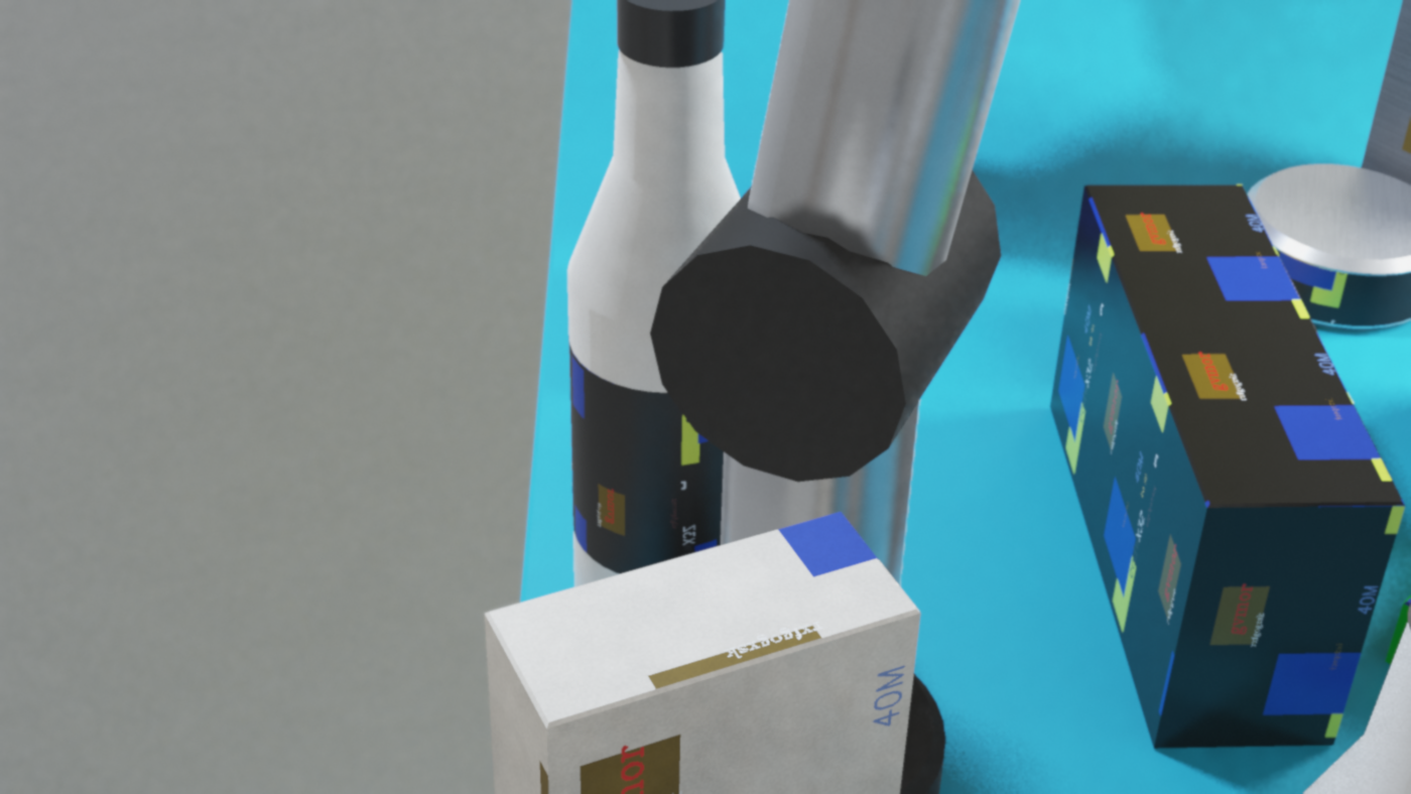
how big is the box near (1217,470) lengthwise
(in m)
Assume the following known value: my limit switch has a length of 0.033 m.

0.207

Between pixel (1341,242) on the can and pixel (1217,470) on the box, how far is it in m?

0.268

